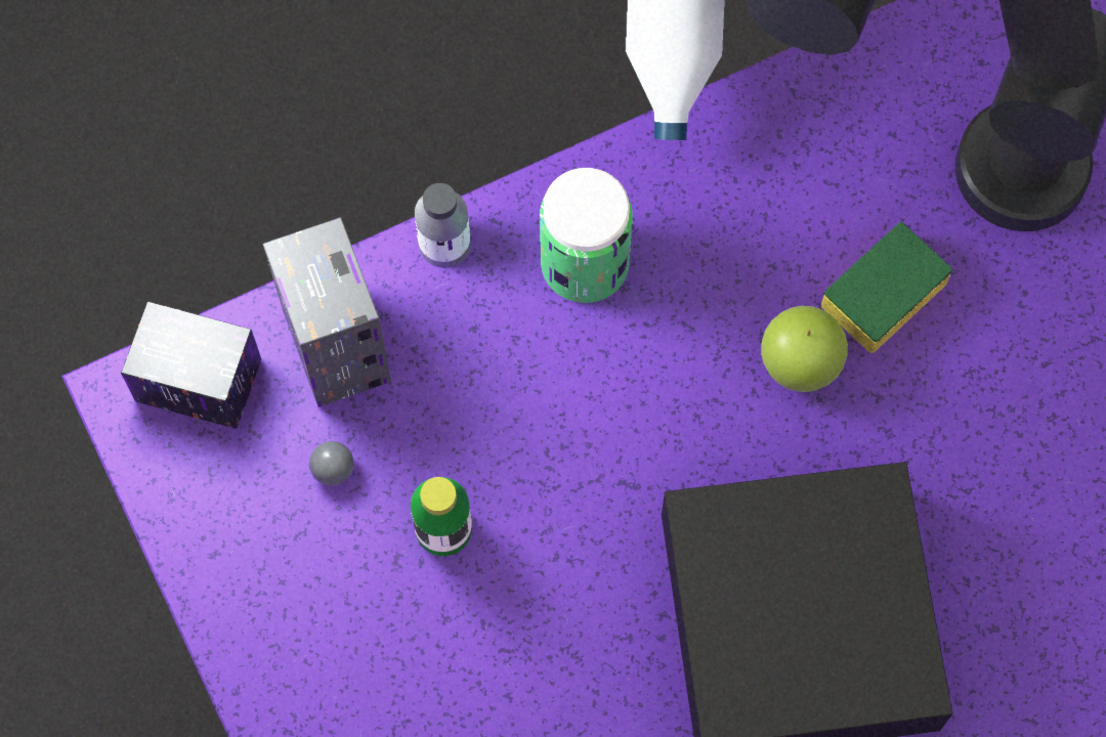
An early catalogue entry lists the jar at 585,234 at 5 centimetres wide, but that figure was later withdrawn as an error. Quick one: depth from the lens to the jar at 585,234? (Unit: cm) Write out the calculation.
Physical size: about 7.8 cm
Opposite edges: (541, 235), (630, 235)
Size in the image = 630 - 541 = 89 px
Focal length: about 2380 px
Depth = focal length * physical size / size in the image = 2380 * 7.8 / 89 = 208.6 cm
